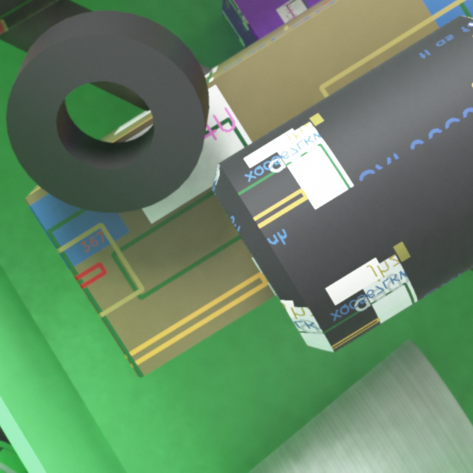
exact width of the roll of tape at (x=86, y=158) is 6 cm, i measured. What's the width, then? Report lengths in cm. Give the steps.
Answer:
Real size = 6.0 cm (your figure)
There's nothing to calculate: the width is 6.0 cm.
